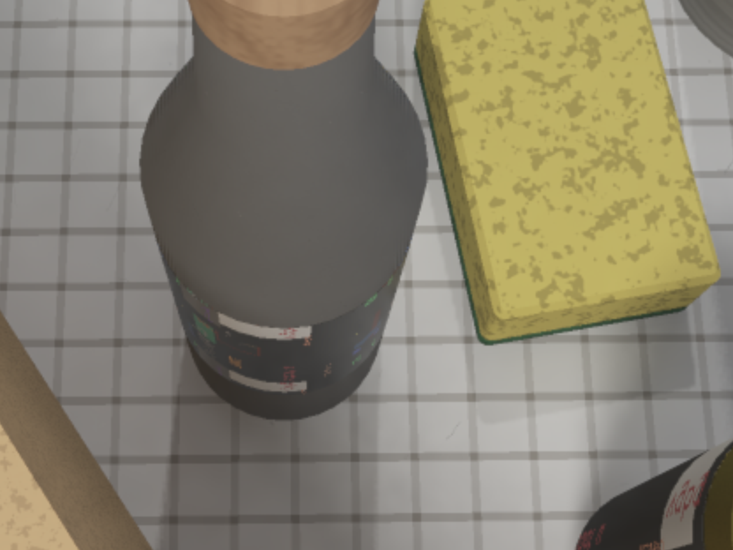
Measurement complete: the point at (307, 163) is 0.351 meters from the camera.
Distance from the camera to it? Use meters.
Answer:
0.351 meters
